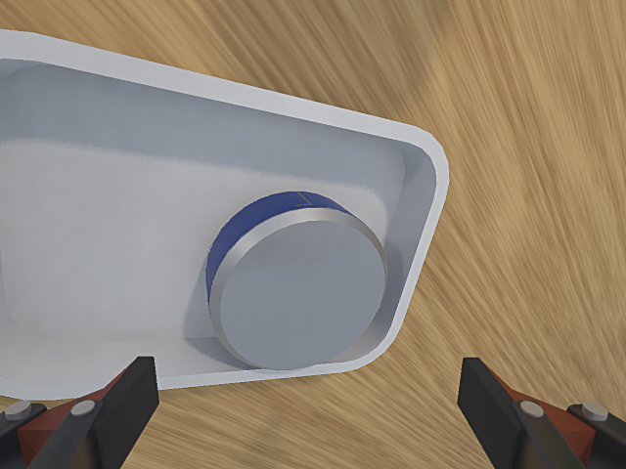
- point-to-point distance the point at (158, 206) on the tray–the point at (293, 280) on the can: 3 in
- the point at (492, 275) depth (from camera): 10 in
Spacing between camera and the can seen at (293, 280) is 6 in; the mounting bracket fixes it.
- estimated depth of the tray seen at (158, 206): 6 in
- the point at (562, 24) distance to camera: 8 in
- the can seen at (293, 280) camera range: 6 in
